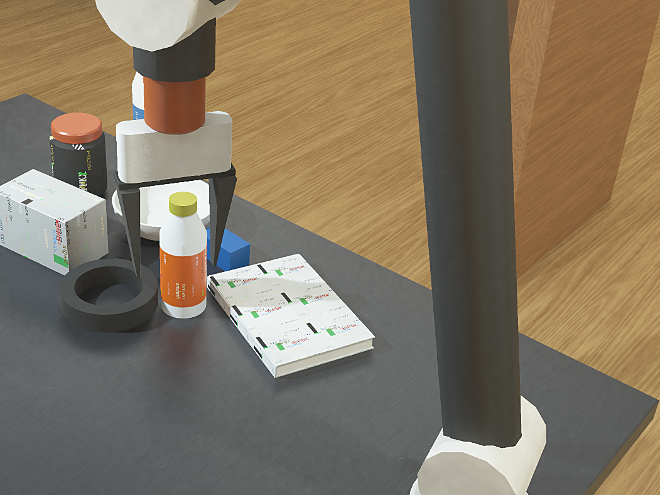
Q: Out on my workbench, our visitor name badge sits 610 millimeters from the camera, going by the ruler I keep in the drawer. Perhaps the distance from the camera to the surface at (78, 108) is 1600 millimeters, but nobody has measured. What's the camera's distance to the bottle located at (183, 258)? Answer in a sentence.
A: I'd say 1073 millimeters.
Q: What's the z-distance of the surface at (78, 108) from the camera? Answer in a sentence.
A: It's 3106 millimeters away.
